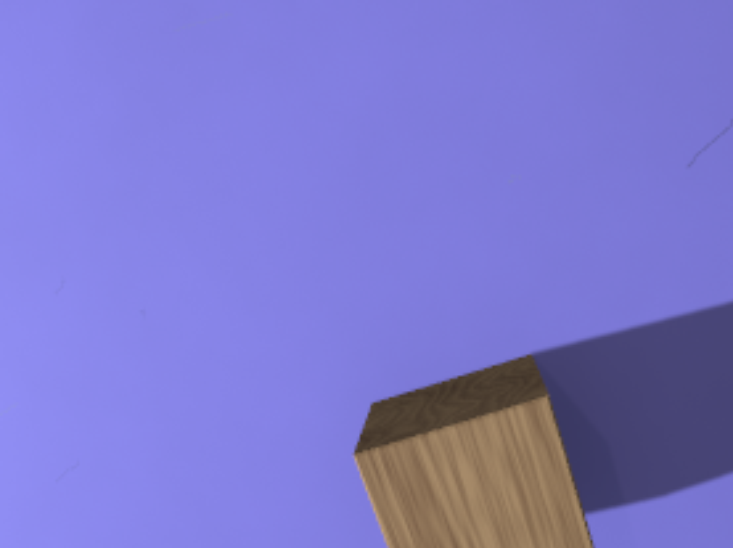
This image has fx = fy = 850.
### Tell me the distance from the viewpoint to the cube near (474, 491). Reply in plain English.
Along the camera's viewing axis, the cube near (474, 491) is 7.3 inches out.

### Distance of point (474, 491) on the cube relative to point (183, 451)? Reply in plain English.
Measured in 3D, the distance from point (474, 491) on the cube to point (183, 451) is 3.7 inches.

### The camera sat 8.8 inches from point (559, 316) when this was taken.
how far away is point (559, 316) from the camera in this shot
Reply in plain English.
In camera coordinates, point (559, 316) has a depth of 8.8 inches.

